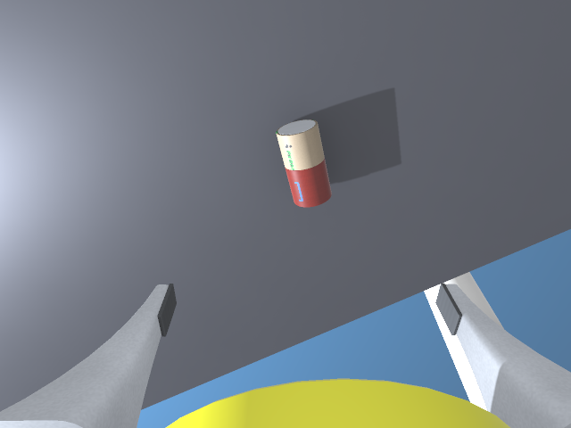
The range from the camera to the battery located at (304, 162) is 9.1 in.
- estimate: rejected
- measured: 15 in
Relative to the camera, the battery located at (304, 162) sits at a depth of 15 in.
